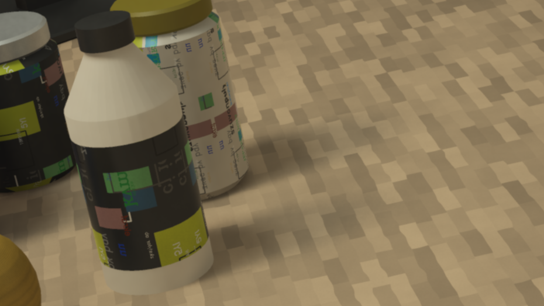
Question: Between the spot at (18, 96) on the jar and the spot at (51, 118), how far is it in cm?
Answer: Looks like 2.9 cm.

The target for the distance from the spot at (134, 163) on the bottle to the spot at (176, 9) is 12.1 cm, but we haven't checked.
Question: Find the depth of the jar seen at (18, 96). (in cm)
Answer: It's 102.5 cm away.

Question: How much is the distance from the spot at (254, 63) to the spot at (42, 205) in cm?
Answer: ~24.9 cm

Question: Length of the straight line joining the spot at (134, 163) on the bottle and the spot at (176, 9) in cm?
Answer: approx 12.9 cm

